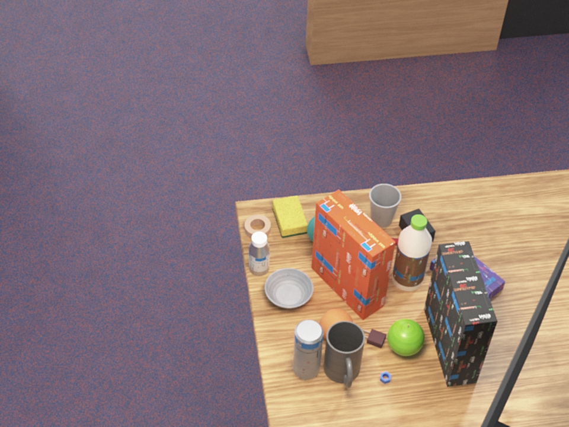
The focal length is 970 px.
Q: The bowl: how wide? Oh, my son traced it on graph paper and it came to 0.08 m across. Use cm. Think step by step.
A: Physical span: about 8.0 cm (from the question)
Answer: 8.0 cm
